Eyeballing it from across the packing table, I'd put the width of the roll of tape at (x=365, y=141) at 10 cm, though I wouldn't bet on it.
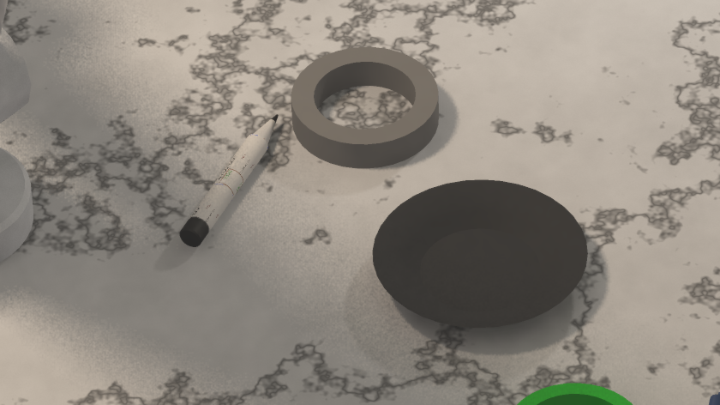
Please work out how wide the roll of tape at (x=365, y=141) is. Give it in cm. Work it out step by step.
Depth ≈ 330.4 cm
Edges: (291, 107), (438, 107)
Size in pixels = 438 − 291 = 147 px
Focal length ≈ 4450 px
Real size = depth × size in pixels ÷ focal length = 330.4 × 147 ÷ 4450 = 10.9 cm
